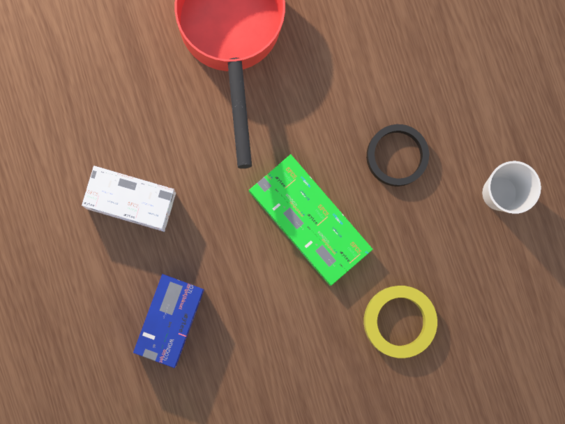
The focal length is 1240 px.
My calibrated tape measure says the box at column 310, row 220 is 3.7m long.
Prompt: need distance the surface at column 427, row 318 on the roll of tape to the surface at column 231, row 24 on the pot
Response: about 0.56m

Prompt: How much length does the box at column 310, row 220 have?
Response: About 0.2m, going by the photo. Is 3.7m a typo?

